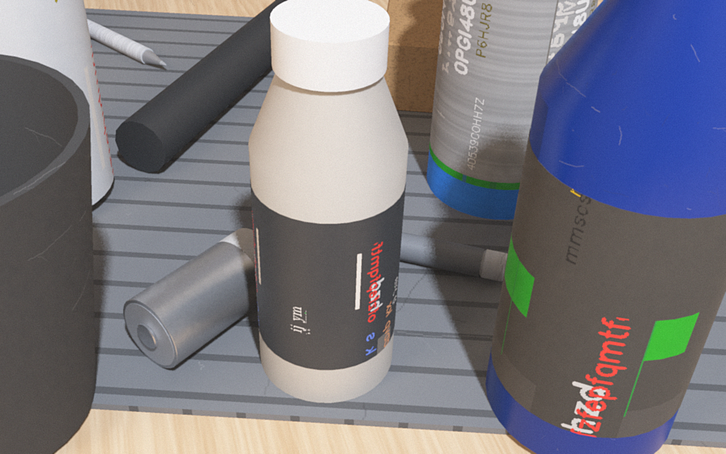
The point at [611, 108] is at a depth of 18.7 centimeters.
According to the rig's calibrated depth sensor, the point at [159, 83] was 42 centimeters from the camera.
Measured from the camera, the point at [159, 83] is 42 centimeters away.
